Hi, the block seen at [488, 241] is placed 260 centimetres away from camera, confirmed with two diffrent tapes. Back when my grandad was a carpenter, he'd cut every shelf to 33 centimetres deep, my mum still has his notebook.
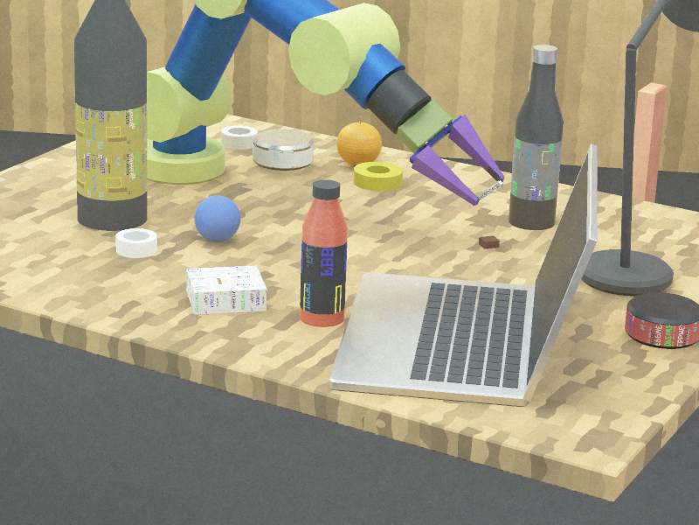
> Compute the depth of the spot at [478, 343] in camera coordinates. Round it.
226 centimetres
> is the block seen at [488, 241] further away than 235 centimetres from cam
yes
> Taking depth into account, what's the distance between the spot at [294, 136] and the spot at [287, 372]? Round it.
79 centimetres
